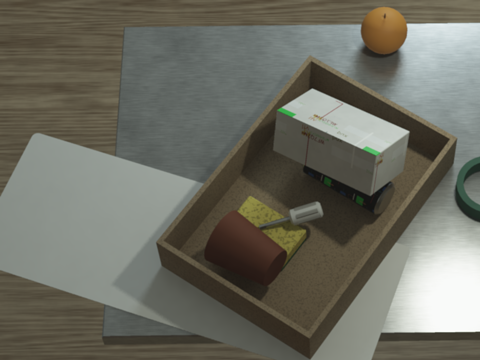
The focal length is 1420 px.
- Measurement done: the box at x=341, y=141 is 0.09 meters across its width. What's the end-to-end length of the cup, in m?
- 0.09 meters.
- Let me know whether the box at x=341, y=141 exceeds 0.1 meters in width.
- Nope.
